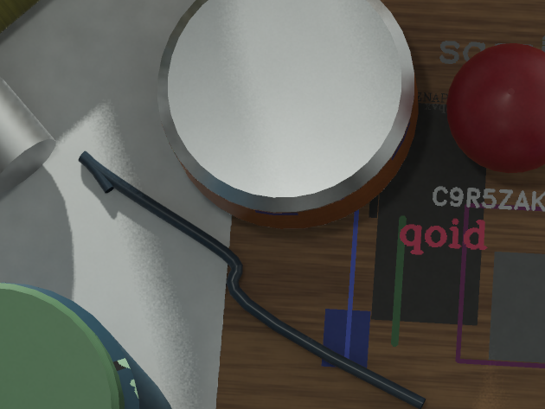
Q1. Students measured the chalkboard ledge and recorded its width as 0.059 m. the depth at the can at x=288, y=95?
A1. roughly 0.89 m

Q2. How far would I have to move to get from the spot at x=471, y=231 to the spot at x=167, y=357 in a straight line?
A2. roughly 0.11 m

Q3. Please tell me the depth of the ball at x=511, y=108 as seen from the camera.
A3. roughly 0.876 m

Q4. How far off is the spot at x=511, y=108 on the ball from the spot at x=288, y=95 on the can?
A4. roughly 0.073 m

